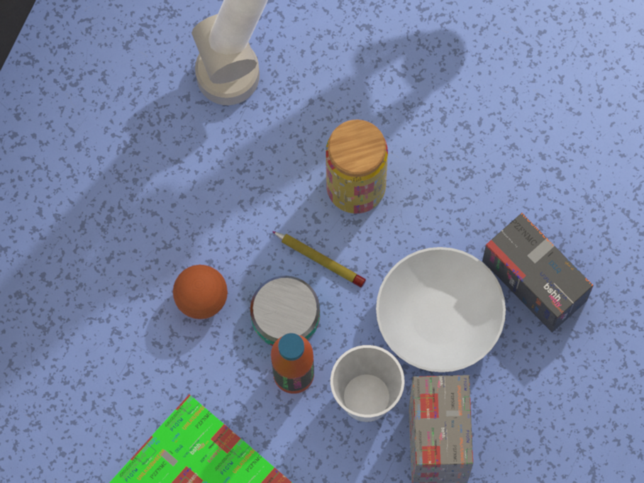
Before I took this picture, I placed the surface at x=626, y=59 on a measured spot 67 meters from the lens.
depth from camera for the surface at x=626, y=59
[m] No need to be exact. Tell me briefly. I think there's been a mix-up: it looks like 2.8 meters, not 67 meters.
